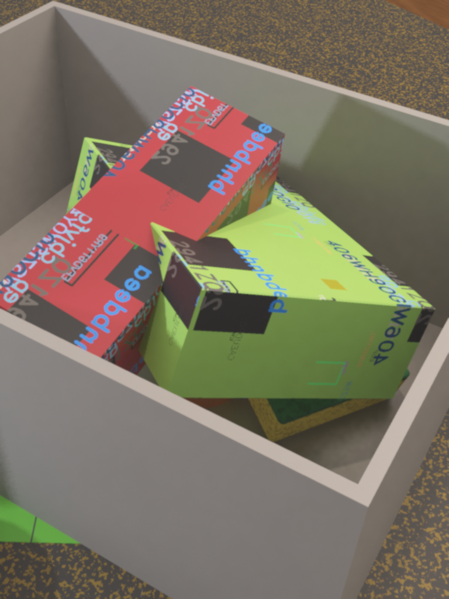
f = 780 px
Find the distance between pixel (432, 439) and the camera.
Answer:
approximately 53 centimeters
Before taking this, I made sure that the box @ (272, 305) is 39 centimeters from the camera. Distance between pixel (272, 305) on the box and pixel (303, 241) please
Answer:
approximately 9 centimeters
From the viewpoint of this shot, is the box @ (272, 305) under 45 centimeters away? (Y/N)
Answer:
Y
